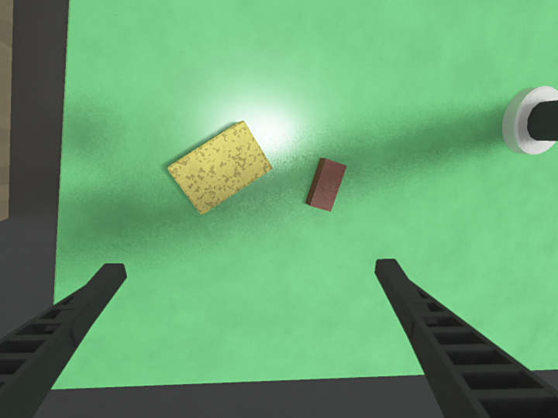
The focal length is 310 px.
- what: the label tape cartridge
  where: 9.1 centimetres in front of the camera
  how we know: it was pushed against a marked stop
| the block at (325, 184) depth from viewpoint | 36 centimetres |
